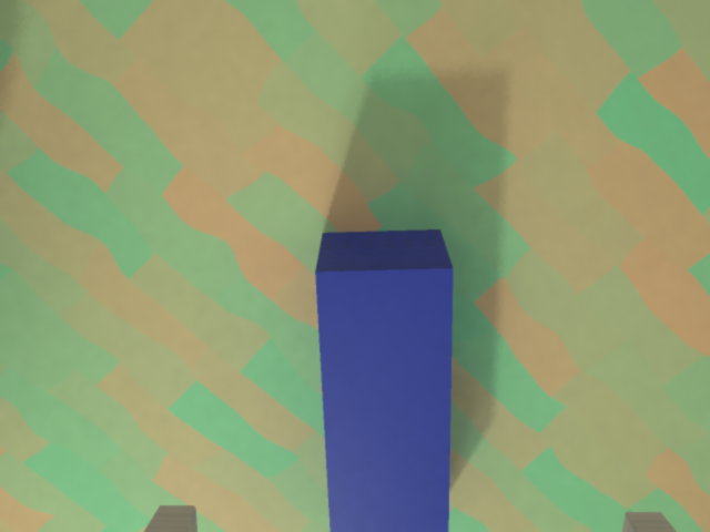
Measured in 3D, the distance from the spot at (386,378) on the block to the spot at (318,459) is 2.7 inches.
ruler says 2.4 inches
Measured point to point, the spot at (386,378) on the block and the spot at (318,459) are 2.4 inches apart.
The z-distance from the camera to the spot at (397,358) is 7.1 inches.
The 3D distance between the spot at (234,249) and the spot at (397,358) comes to 2.3 inches.
